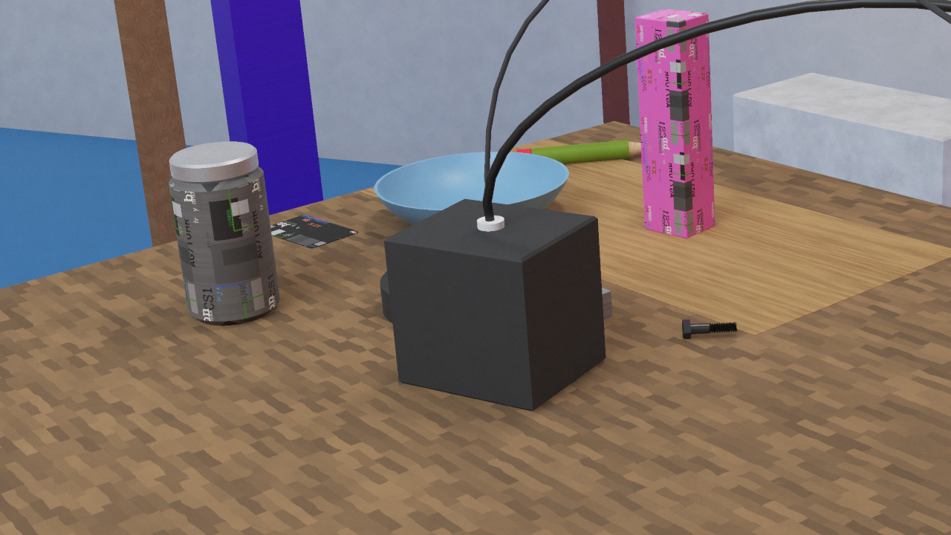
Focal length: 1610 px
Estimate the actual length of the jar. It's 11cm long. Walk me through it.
True span = 11.0 cm (given)
No estimate is needed, so the answer is 11.0 cm.
